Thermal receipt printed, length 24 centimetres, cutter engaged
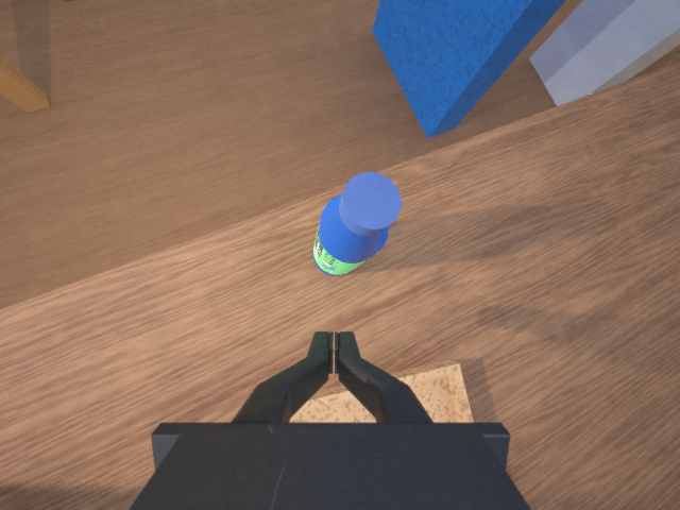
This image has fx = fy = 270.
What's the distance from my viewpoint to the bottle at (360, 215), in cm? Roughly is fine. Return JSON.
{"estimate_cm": 13}

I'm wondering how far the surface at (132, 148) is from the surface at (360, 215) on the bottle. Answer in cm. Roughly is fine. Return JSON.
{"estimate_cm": 111}

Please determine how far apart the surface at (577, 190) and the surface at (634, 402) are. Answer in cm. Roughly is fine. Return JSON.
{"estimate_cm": 24}

